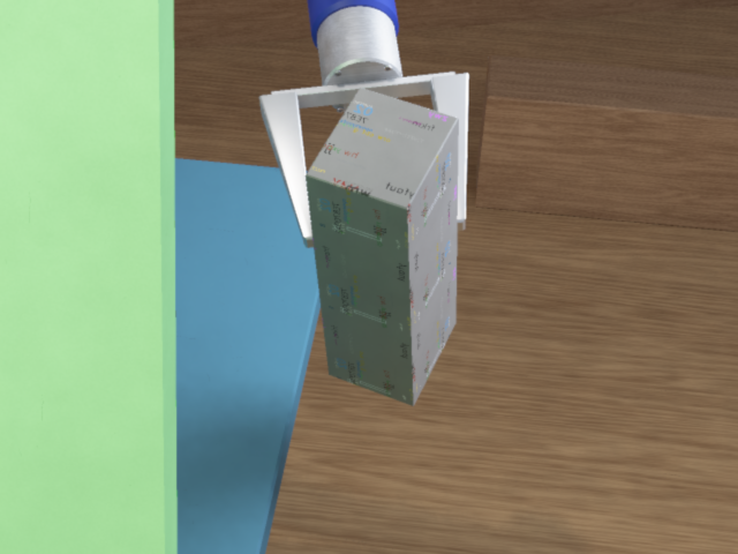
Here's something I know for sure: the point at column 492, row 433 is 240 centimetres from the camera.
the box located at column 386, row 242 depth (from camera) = 83.3 centimetres
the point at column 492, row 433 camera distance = 240 centimetres
